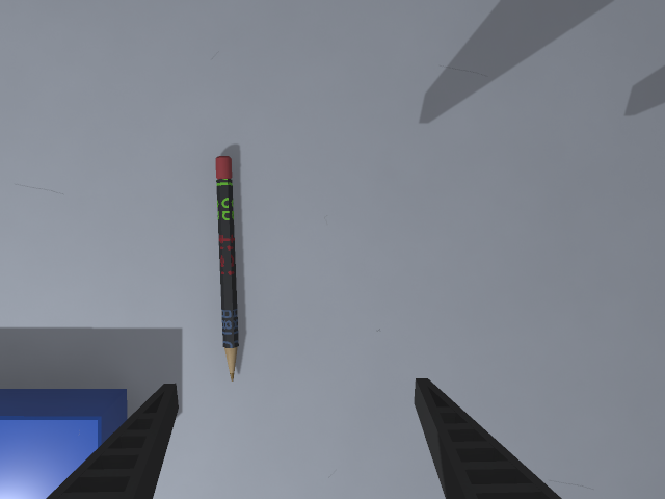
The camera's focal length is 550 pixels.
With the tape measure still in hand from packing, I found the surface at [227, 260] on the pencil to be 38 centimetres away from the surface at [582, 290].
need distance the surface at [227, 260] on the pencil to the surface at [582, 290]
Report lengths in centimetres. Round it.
38 centimetres.
